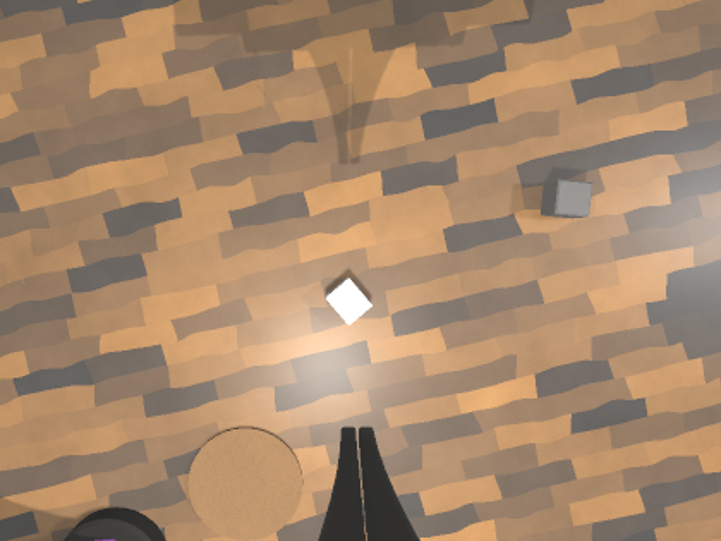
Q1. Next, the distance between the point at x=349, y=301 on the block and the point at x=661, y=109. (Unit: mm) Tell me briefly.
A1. It's about 303 millimeters.

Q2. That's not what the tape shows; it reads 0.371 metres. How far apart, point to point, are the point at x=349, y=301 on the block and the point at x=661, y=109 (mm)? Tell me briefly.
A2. Based on your figure, 371 millimeters.

